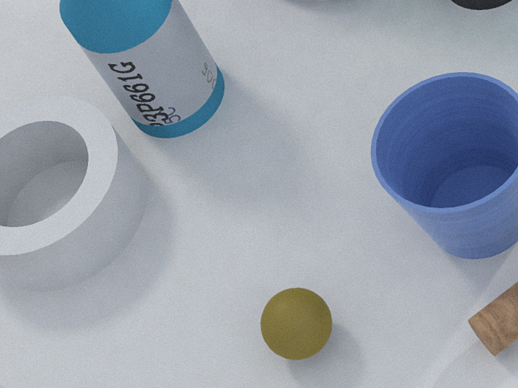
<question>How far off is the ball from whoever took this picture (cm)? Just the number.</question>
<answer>83.4</answer>
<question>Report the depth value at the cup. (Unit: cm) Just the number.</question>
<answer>90.2</answer>
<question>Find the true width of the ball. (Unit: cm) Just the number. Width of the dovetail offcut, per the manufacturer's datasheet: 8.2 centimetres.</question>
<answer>4</answer>
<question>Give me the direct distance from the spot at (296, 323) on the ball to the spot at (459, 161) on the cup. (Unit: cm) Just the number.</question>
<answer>14.3</answer>
